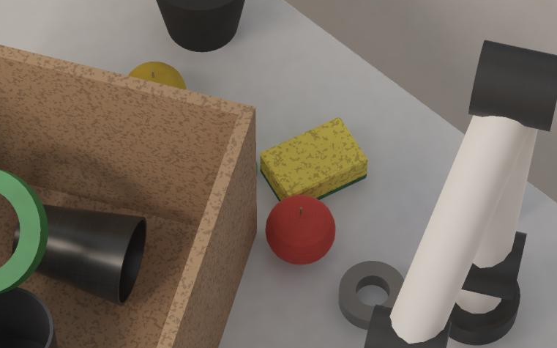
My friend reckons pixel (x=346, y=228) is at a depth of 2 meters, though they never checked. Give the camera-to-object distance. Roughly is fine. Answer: It's roughly 1.9 meters from the lens.
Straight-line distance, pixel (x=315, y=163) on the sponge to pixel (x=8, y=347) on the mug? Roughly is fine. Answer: About 0.3 meters.
